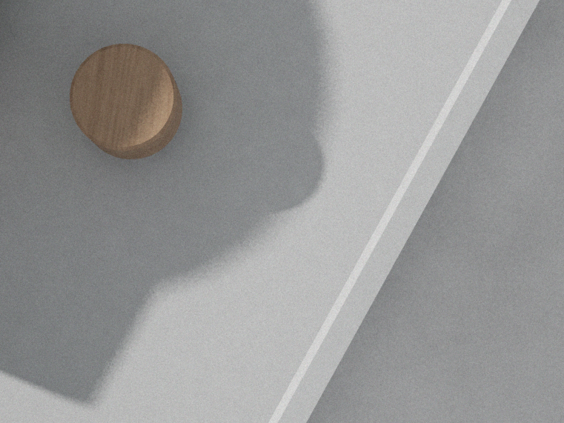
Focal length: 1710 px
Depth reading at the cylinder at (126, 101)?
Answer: 49.3 cm.
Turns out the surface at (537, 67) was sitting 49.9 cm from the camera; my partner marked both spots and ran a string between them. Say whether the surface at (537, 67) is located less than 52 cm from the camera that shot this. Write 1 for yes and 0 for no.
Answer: 1
